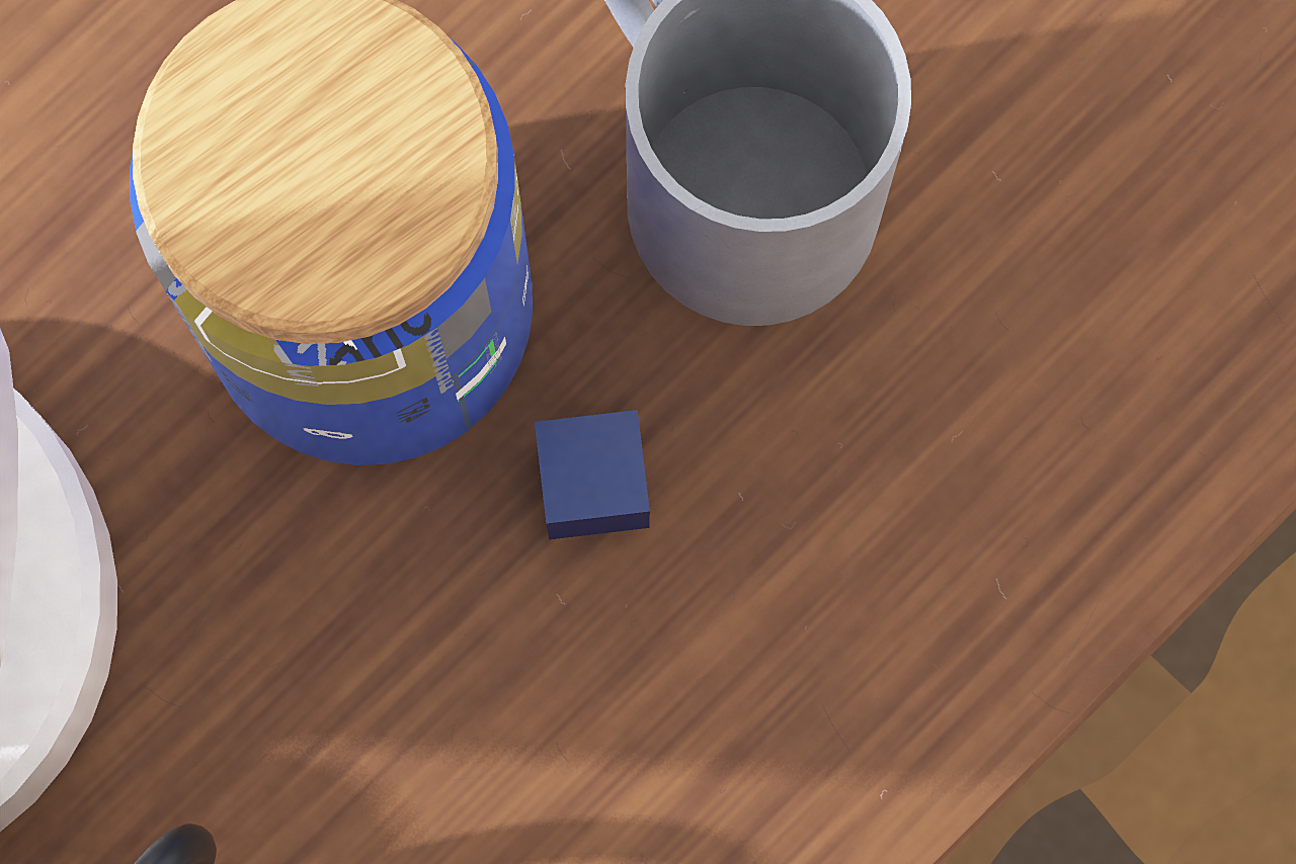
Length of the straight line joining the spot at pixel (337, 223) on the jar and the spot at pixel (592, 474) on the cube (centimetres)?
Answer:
13.7
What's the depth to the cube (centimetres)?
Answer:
80.8
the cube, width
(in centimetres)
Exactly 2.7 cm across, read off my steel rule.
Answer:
2.7
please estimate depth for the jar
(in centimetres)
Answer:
73.1
